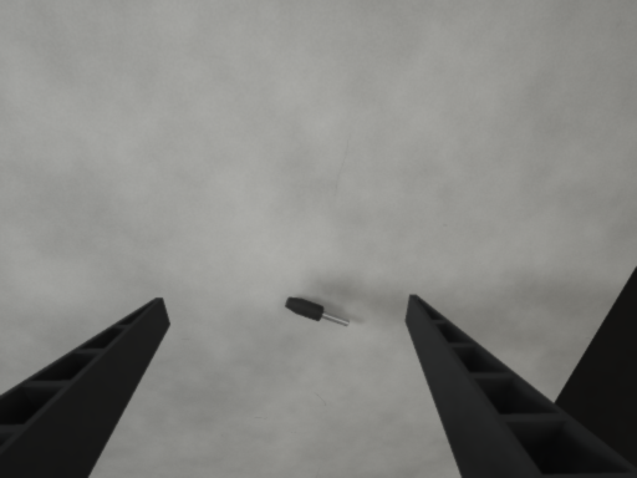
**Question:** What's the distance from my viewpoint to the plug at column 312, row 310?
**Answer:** 15.1 centimeters

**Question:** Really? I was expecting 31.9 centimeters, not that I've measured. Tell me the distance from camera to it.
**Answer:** 15.1 centimeters

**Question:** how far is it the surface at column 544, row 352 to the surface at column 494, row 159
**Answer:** 14.4 centimeters

